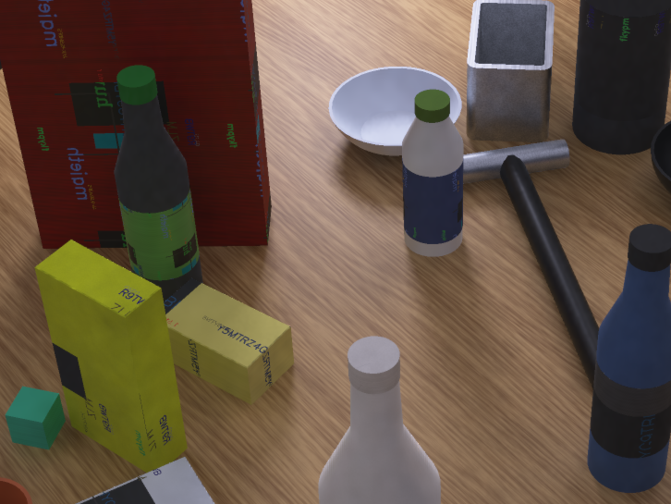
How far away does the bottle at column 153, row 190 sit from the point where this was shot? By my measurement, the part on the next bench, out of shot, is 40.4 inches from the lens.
50.7 inches
